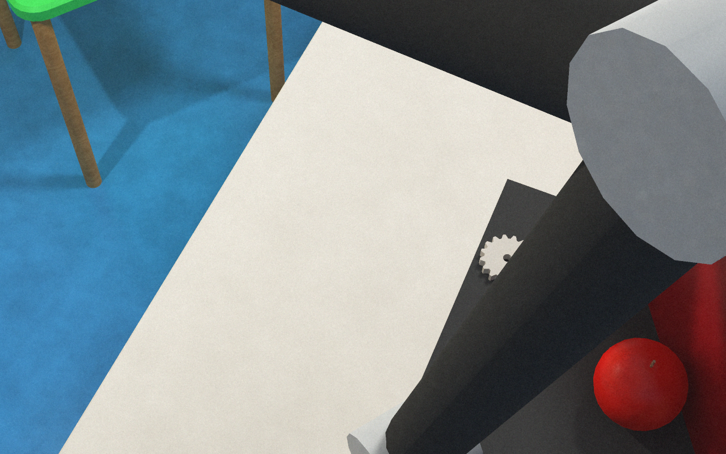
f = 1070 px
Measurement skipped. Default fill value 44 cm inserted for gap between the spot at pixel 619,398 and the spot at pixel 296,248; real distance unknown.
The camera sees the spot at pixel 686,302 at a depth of 90.6 cm.
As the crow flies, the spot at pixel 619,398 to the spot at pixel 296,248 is 33.1 cm.
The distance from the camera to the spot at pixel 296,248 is 102 cm.
